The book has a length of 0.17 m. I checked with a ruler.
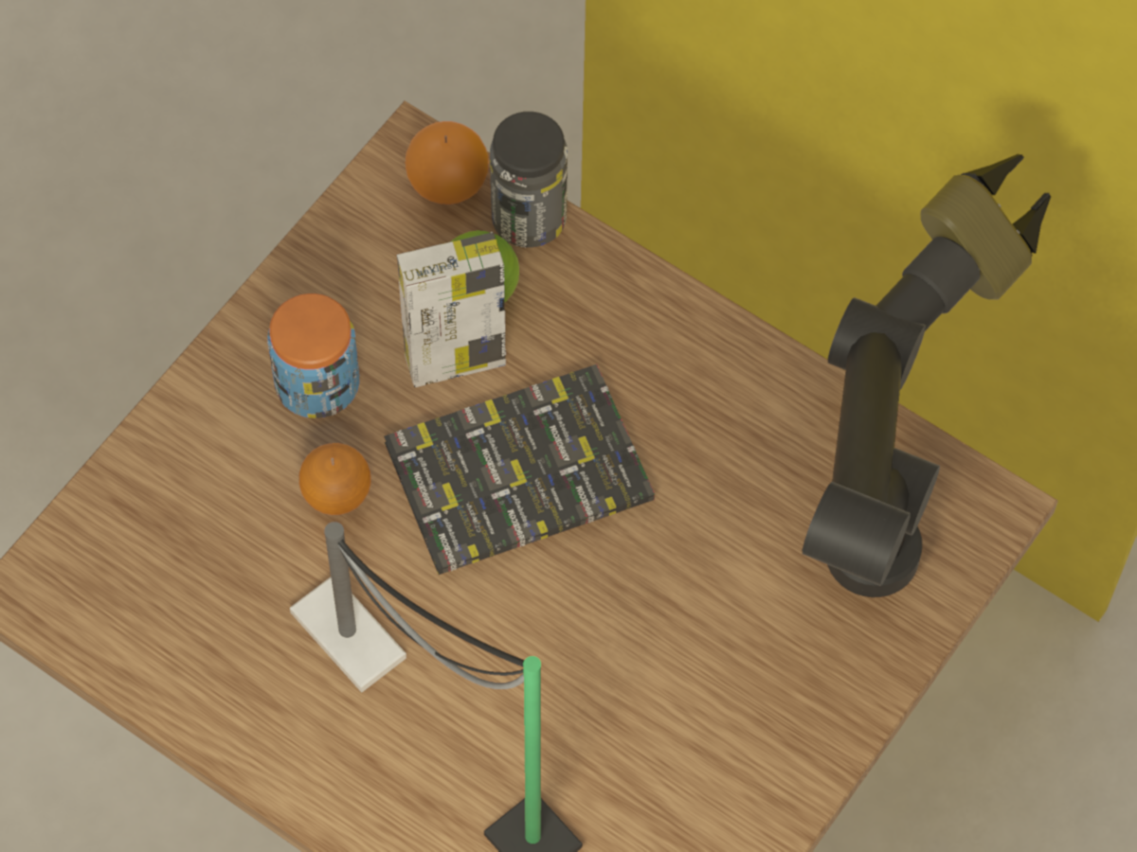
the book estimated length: 0.17 m
